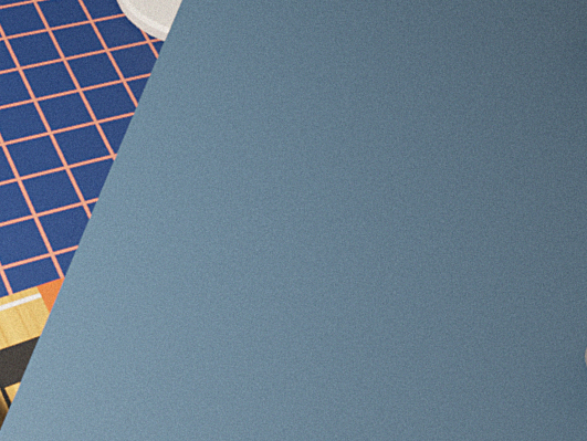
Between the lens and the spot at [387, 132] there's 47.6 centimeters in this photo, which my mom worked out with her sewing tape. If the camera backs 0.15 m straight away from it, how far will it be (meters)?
0.626 m.
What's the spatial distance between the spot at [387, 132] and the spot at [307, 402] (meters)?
0.135 m.
